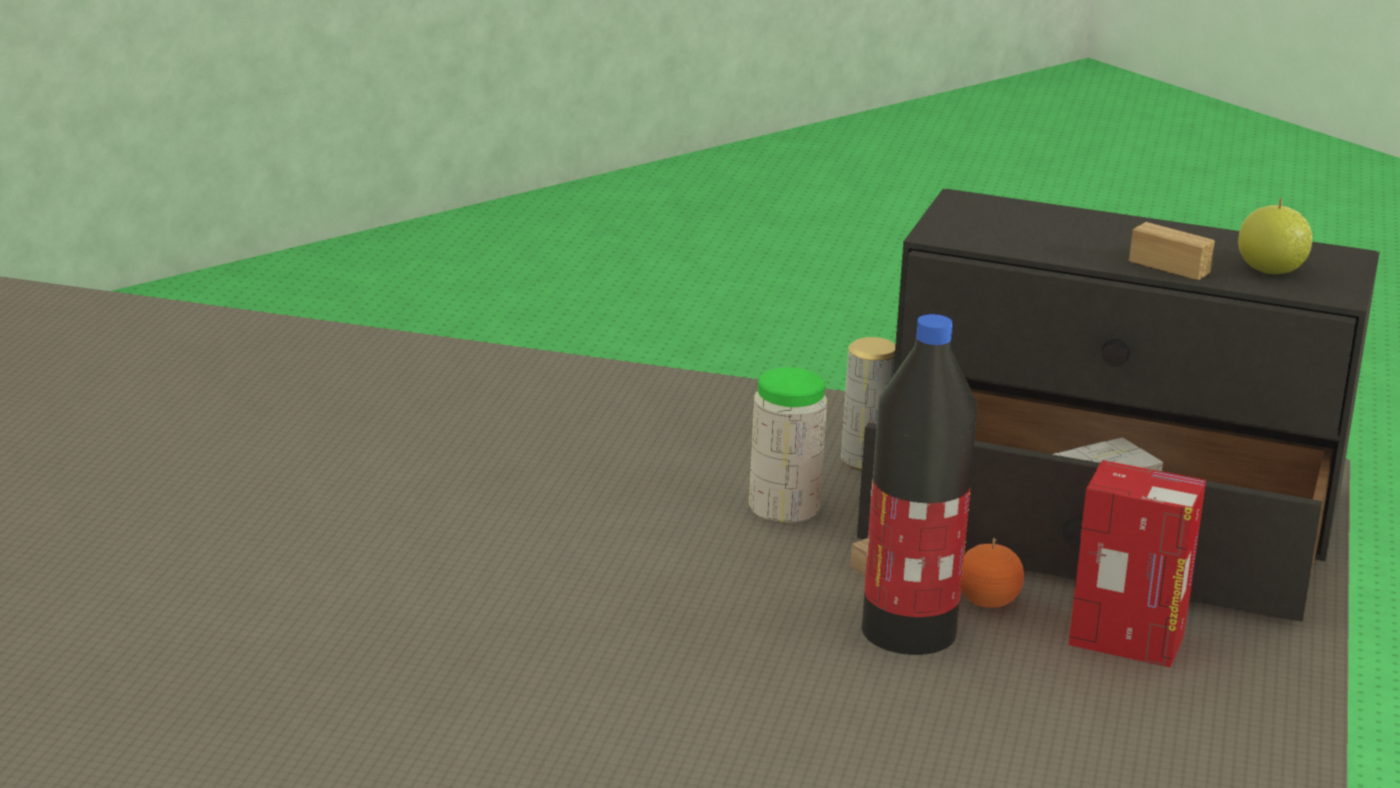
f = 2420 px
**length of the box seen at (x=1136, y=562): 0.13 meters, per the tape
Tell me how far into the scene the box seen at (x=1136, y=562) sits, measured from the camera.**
Approx. 1.61 meters

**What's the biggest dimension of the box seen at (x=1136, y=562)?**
0.13 meters

